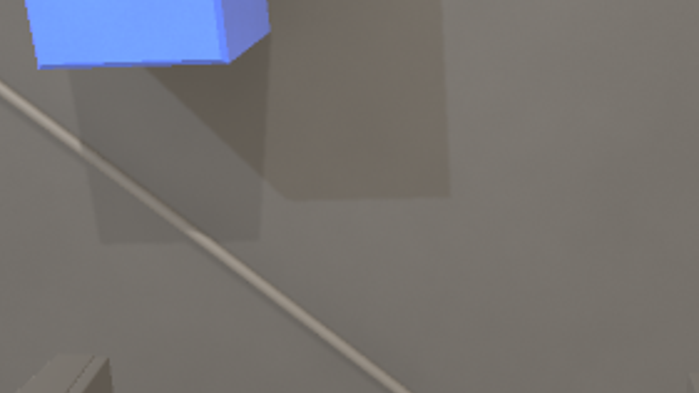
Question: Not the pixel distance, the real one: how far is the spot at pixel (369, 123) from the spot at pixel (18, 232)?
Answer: About 0.098 metres.

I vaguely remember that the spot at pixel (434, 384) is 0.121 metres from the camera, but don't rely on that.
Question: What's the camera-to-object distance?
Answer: It's about 0.256 metres away.

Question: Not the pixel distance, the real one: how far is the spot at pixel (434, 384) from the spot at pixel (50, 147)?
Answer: Around 0.116 metres, point to point.

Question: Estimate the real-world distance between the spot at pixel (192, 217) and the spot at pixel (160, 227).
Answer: Straight line: 0.009 metres.

